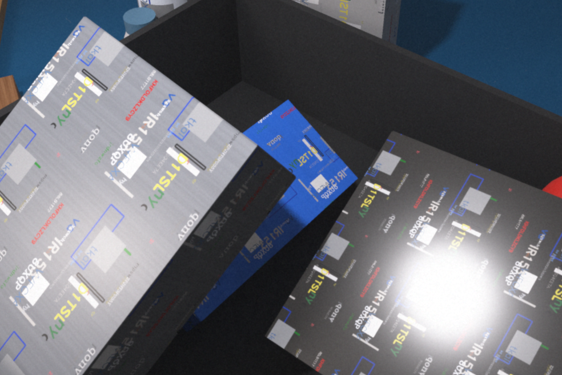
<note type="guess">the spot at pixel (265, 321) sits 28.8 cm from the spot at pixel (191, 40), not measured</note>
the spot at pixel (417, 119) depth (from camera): 59.8 cm
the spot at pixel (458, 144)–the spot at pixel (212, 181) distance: 28.4 cm
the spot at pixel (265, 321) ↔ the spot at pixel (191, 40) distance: 27.8 cm
